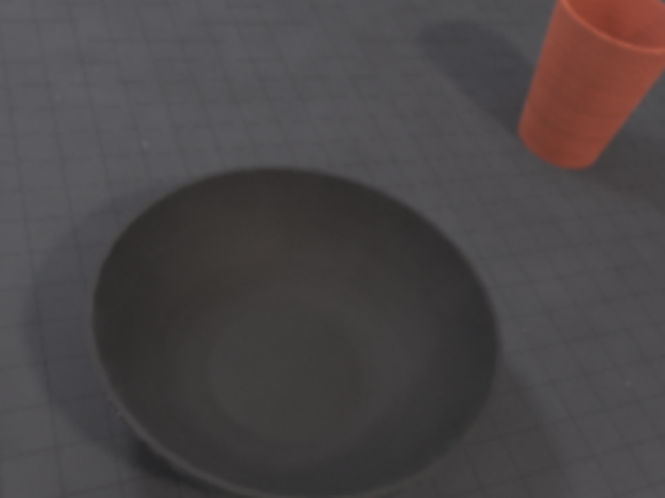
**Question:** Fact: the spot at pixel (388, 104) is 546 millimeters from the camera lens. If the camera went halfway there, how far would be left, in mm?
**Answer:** 273 millimeters

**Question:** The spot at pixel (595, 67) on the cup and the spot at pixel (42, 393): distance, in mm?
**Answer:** 342 millimeters

